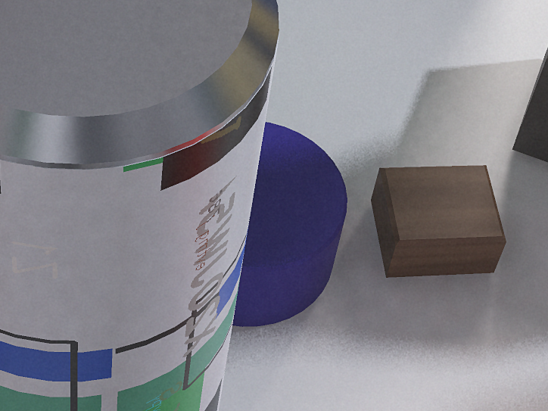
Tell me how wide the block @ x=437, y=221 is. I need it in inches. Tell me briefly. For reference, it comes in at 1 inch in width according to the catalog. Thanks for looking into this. According to the information above, 1 inch.
